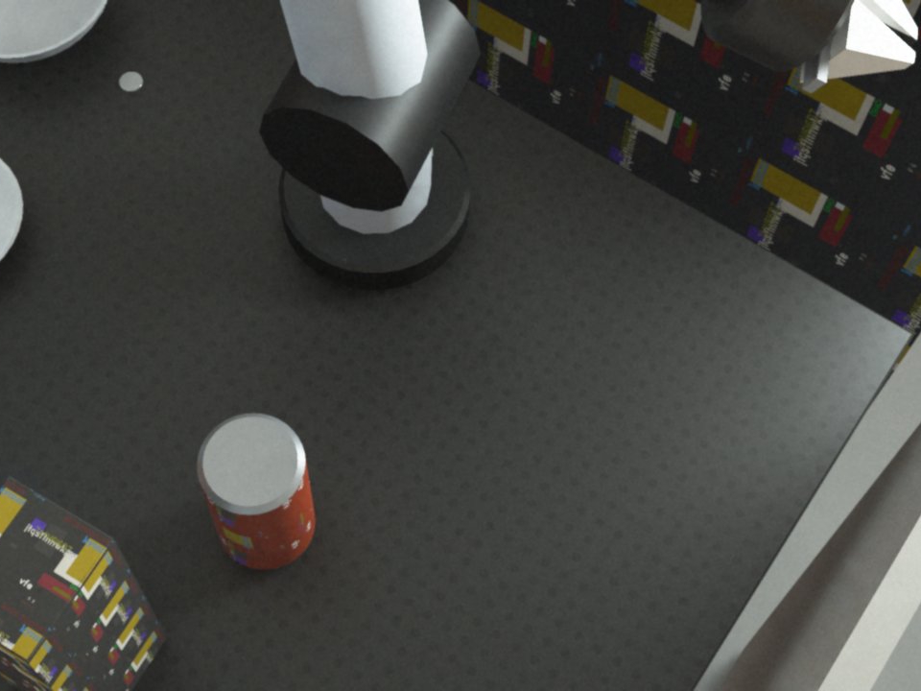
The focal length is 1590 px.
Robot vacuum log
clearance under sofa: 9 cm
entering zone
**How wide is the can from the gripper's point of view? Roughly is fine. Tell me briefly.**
Just about 6 cm.

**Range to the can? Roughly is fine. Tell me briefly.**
Somewhere near 96 cm.

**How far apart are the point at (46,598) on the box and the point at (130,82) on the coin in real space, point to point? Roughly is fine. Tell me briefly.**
Just about 51 cm.

